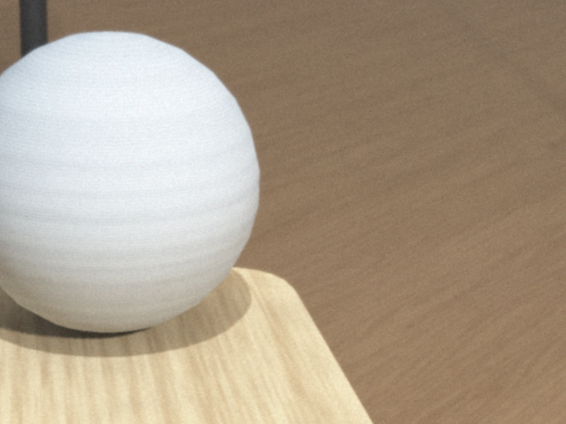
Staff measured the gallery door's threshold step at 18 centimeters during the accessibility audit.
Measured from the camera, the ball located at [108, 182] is 27 centimeters away.
